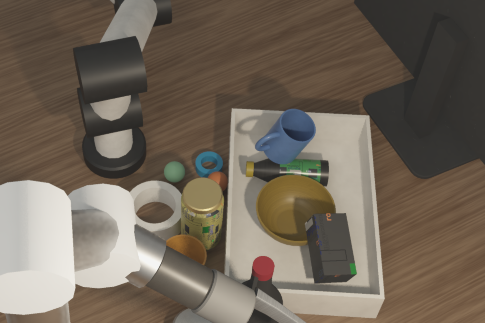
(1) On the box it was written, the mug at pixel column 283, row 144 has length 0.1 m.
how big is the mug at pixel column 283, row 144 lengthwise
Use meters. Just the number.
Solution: 0.1
